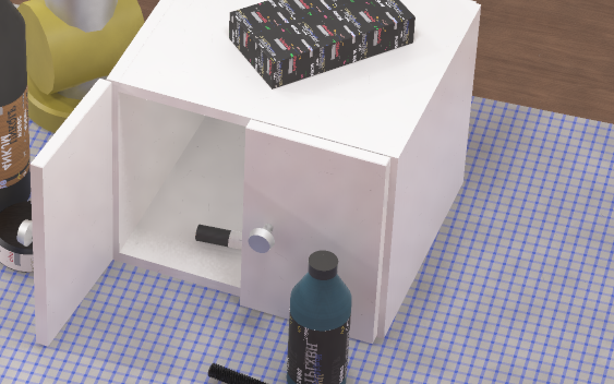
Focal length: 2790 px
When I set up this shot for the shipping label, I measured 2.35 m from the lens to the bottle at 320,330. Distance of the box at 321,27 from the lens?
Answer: About 2.4 m.
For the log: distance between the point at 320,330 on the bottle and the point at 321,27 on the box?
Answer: About 0.26 m.
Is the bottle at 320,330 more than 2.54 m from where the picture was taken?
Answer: Nope.
